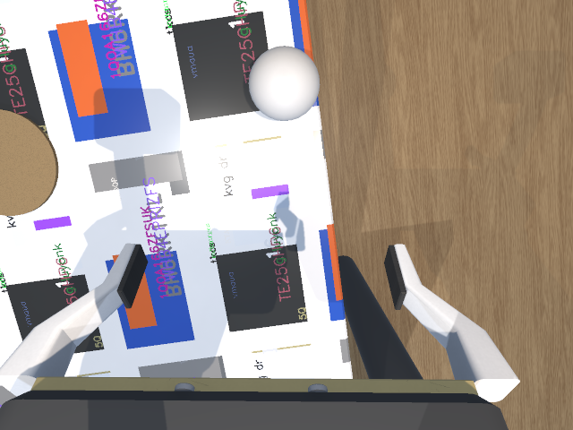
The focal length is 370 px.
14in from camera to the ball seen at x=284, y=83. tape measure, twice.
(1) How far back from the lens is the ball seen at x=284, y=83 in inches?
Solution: 14in.
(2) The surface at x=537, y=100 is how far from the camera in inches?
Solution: 59.2in.
